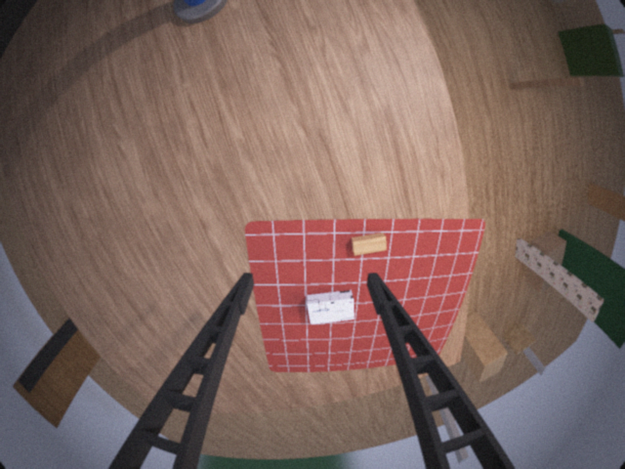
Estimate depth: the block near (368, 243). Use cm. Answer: 37.3
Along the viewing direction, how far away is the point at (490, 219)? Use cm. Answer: 136.8
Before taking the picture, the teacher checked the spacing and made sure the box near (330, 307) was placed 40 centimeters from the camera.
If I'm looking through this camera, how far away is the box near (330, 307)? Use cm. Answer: 40
